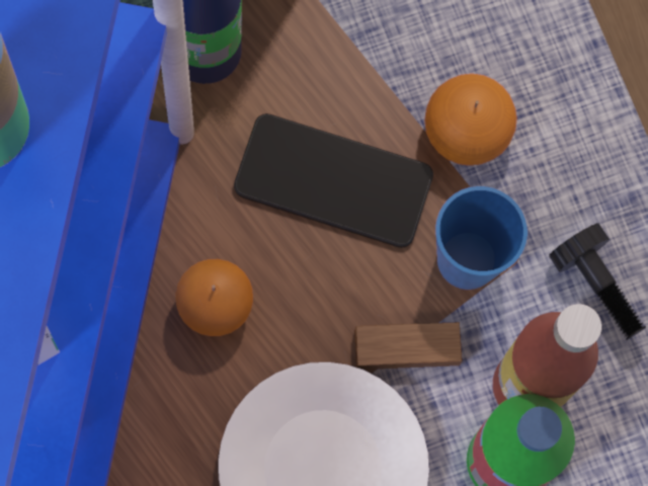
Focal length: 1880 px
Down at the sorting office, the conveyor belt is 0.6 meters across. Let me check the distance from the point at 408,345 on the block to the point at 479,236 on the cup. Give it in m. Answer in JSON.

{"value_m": 0.11}

